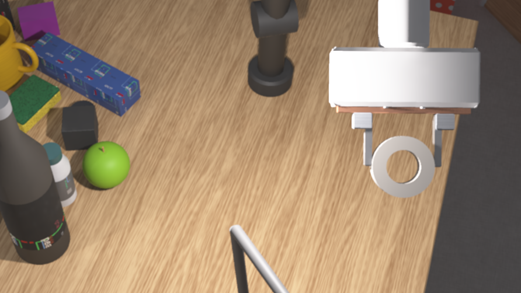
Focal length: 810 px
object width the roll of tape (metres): 0.058
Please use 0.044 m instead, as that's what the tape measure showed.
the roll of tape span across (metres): 0.044
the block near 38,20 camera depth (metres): 1.014
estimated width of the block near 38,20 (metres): 0.045
